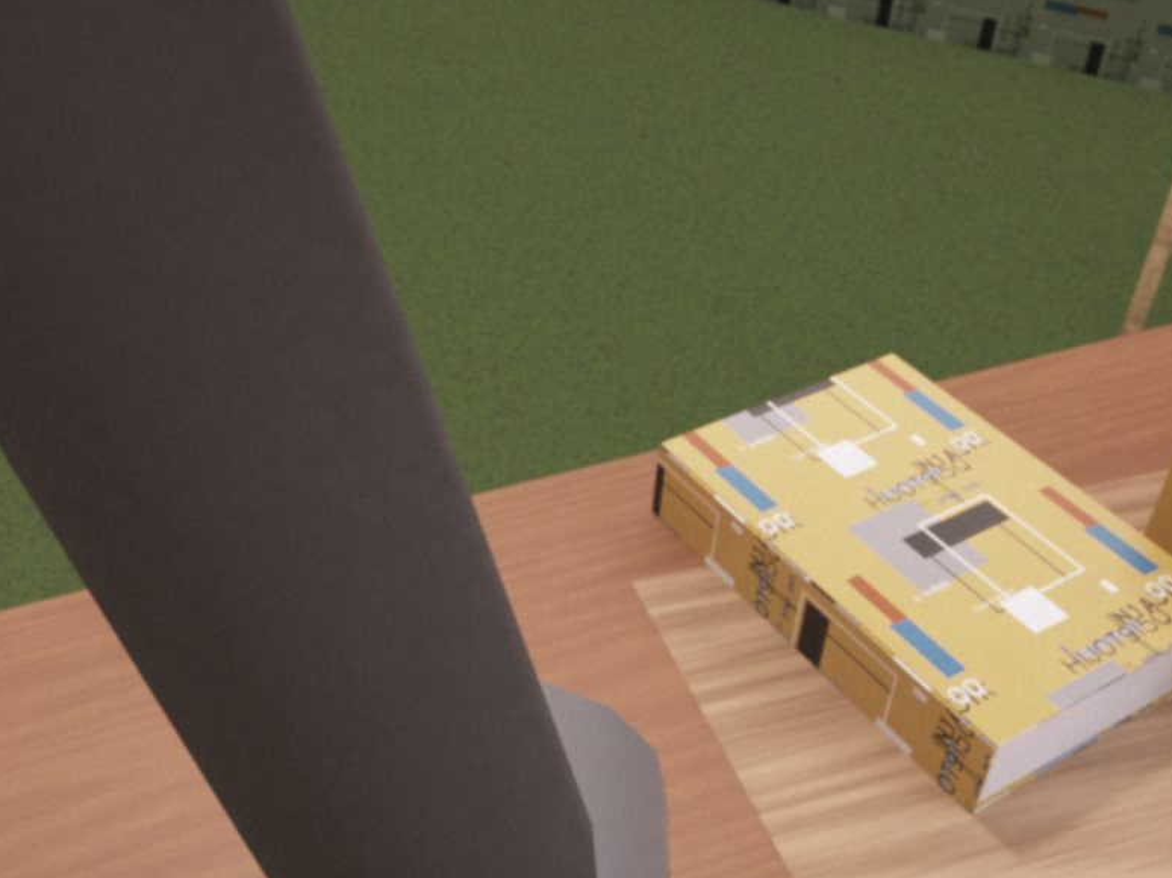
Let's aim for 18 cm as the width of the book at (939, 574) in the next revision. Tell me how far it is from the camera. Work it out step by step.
True size ≈ 18.4 cm
Endpoints: (778, 399), (1121, 726)
Apparent size = √((1121 - 778)² + (726 - 399)²) = 474 px
Focal length ≈ 1500 px
Distance = focal length × true size / apparent size = 1500 × 18.4 / 474 = 58.2 cm
